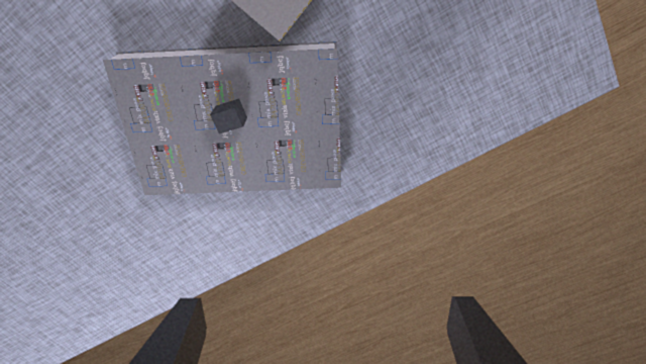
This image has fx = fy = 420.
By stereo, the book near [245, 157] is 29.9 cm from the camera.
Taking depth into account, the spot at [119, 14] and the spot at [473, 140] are 25.7 cm apart.
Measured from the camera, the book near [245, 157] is 29.9 cm away.
